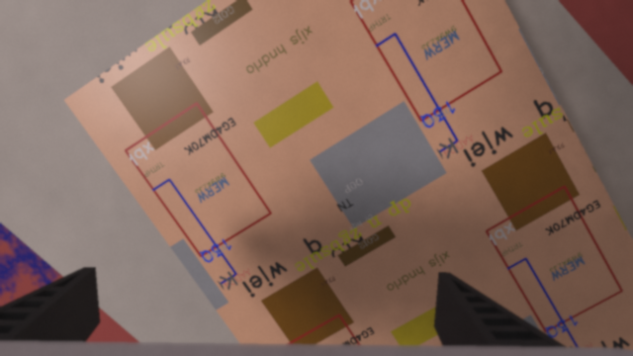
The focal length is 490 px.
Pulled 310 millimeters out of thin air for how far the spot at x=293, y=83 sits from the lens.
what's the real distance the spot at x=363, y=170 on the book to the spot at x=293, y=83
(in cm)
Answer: About 4.5 centimeters.
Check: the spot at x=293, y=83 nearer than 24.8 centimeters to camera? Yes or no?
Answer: Yes.
